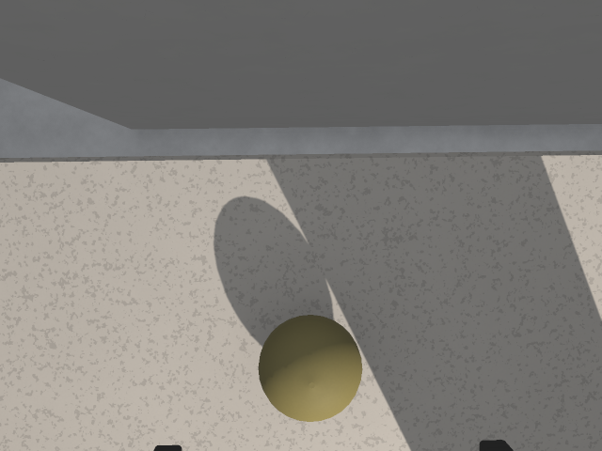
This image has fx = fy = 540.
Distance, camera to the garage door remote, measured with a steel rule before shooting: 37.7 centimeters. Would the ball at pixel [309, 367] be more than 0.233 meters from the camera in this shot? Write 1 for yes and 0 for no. 0
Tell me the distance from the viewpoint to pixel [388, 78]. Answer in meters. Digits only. 0.633
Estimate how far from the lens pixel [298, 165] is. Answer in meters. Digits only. 0.223
